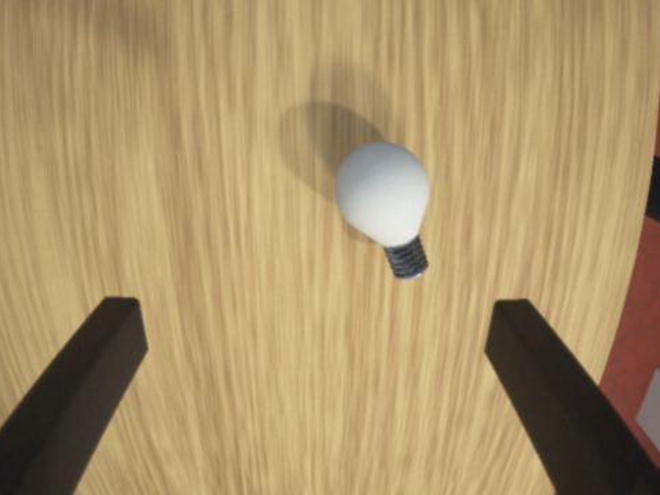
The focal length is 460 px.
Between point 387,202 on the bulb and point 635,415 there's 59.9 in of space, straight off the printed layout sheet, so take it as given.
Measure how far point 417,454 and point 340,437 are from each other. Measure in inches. 1.7 in
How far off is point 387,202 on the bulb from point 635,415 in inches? Straight line: 59.9 in.
